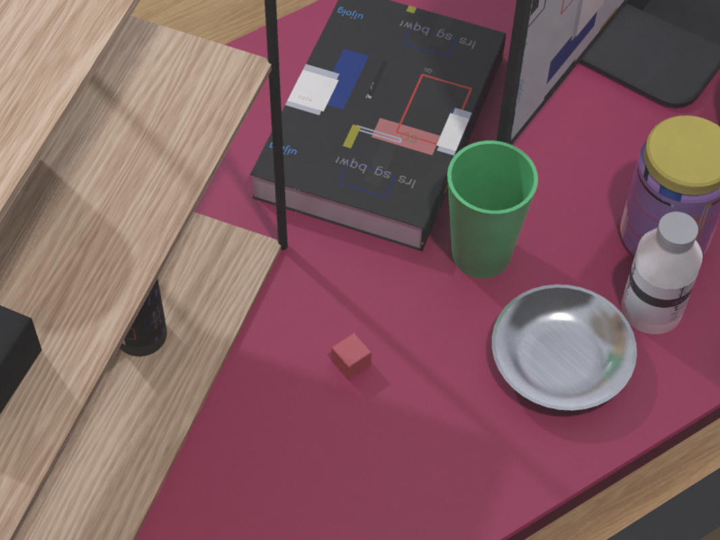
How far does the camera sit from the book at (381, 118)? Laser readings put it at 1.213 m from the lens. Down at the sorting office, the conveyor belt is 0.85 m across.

1.213 m

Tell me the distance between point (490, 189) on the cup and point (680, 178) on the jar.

About 0.144 m

